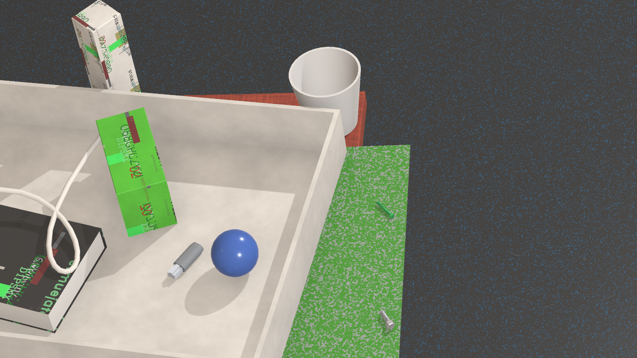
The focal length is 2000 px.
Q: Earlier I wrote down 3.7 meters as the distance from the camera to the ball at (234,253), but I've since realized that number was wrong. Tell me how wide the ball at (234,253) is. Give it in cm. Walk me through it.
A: Distance from the camera ~ 235.0 cm
Edges: (211, 253), (258, 253)
Size in the image = 258 - 211 = 47 px
True size = distance from the camera * size in the image / focal length = 235.0 * 47 / 2000 = 5.5 cm
